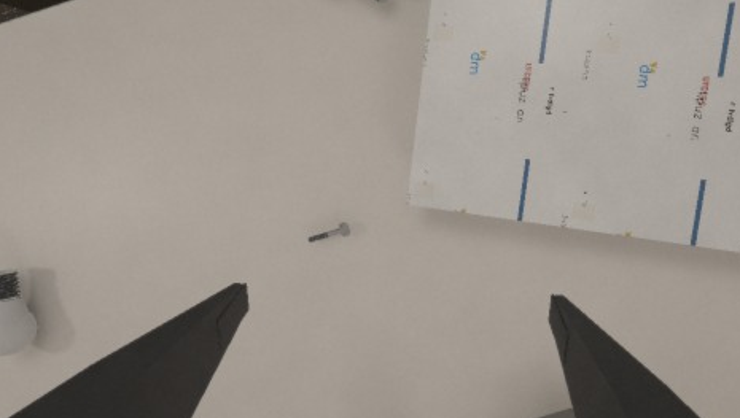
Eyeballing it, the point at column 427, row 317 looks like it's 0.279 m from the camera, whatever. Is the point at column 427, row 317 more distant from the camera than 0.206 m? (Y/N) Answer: Y
